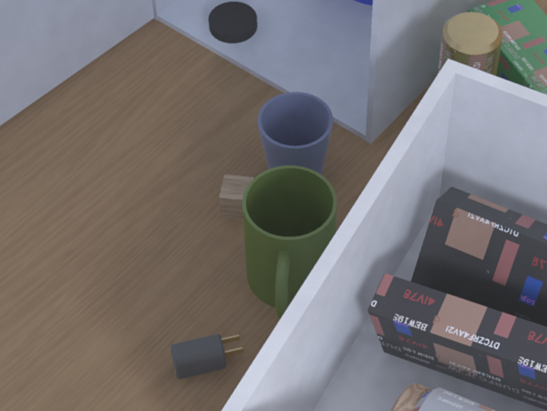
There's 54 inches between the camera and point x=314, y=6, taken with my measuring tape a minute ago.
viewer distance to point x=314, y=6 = 54 inches.
